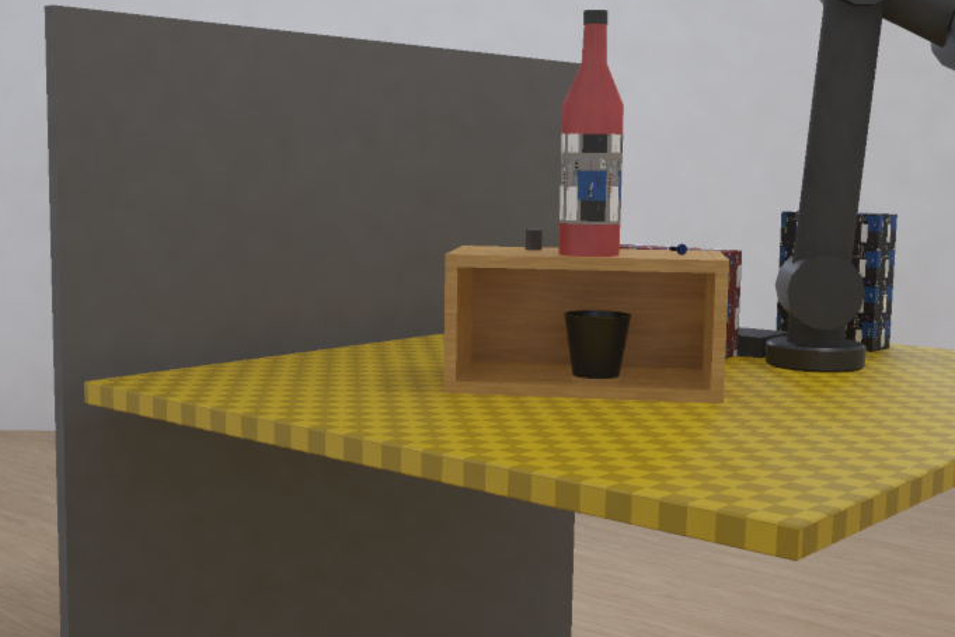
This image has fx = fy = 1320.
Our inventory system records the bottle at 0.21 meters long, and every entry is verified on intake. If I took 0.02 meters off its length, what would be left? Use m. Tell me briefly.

That comes to 0.19 meters.

